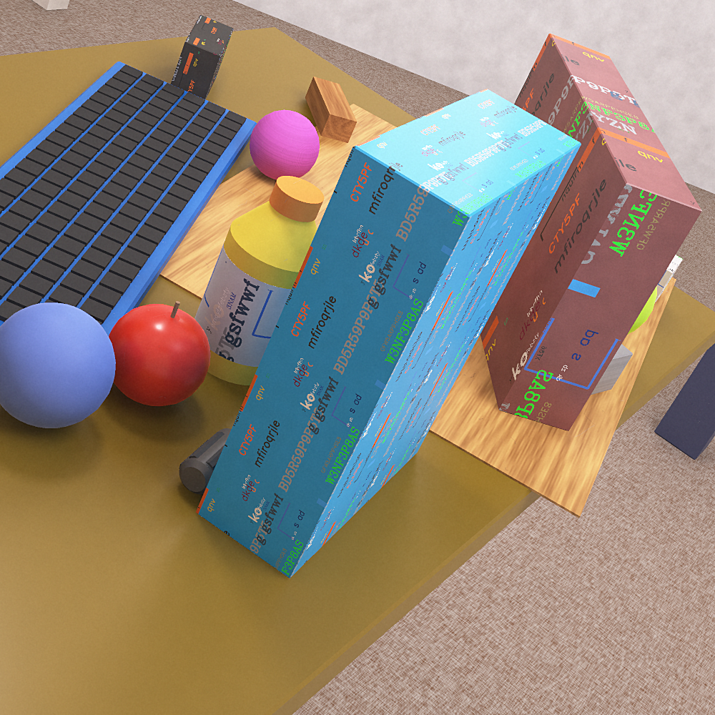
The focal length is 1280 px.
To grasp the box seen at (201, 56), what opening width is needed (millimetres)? Just about 34 millimeters.
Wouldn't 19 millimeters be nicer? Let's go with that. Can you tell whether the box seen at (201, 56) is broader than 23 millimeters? Yes
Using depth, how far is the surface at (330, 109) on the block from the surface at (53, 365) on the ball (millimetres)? Around 574 millimeters, point to point.
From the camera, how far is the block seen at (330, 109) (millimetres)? Somewhere near 1159 millimeters.
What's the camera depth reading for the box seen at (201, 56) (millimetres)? Around 1088 millimeters.
